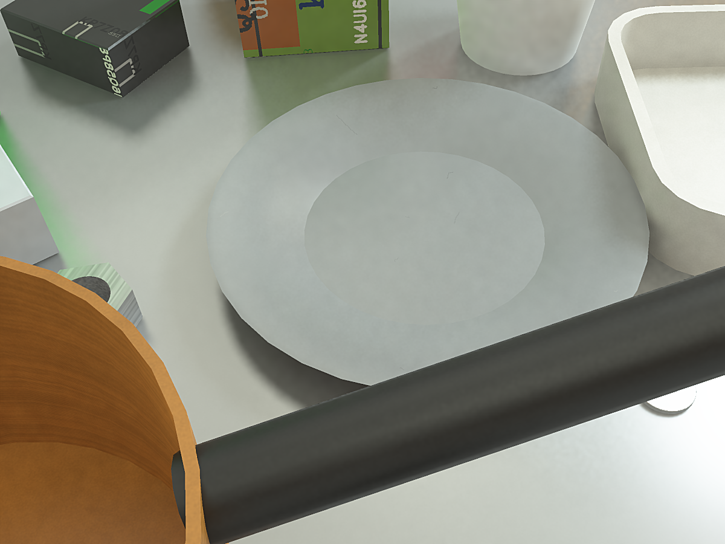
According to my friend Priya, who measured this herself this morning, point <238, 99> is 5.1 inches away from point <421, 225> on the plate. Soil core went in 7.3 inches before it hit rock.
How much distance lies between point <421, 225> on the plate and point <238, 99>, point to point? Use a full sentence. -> As the crow flies, point <421, 225> on the plate to point <238, 99> is 5.1 inches.
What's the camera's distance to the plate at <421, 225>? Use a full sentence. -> The camera sees the plate at <421, 225> at a depth of 13.2 inches.
